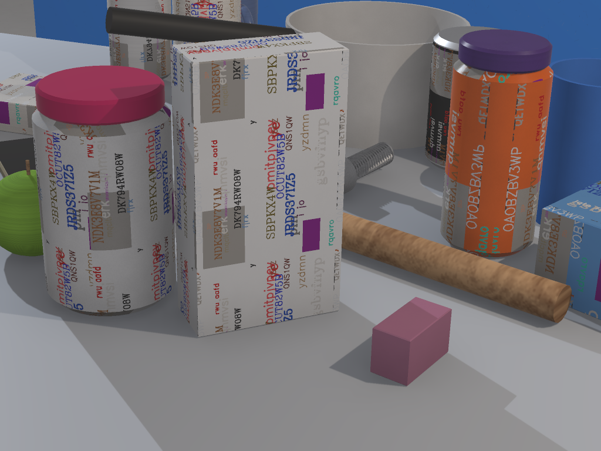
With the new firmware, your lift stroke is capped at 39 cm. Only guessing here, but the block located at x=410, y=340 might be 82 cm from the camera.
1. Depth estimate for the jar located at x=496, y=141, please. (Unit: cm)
72.5 cm
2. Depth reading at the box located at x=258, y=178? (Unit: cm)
62.9 cm
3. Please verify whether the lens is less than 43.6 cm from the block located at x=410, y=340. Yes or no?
no
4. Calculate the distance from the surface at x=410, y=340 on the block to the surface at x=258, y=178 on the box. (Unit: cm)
12.8 cm
